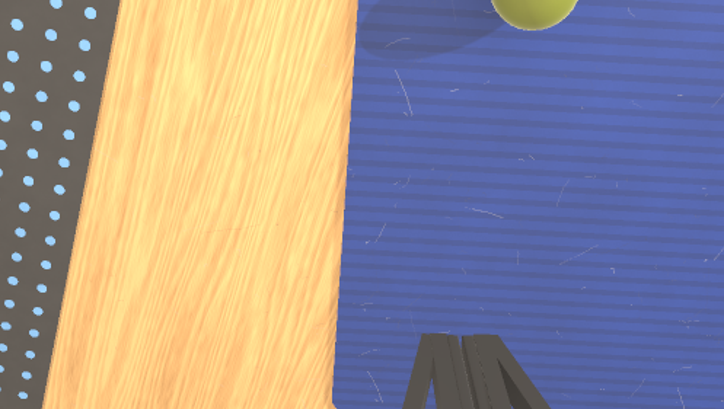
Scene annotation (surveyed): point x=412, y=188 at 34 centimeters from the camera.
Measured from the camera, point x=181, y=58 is 31 centimeters away.
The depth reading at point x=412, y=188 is 34 centimeters.
